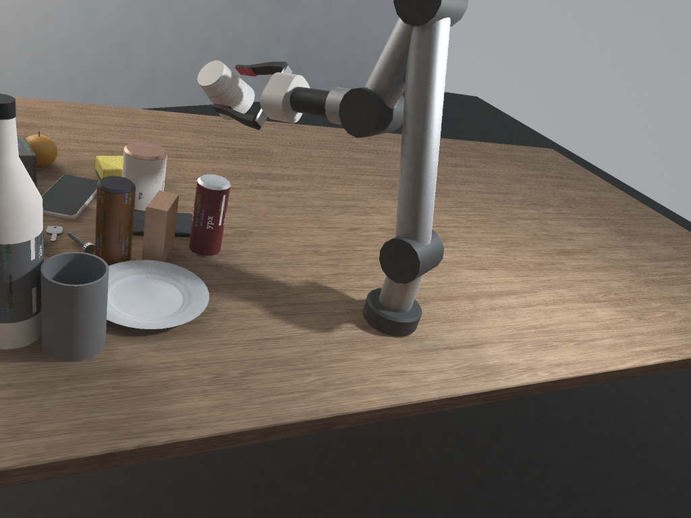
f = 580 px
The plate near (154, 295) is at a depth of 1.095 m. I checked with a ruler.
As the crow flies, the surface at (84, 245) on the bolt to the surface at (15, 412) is 0.423 m.
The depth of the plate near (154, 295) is 1.095 m.
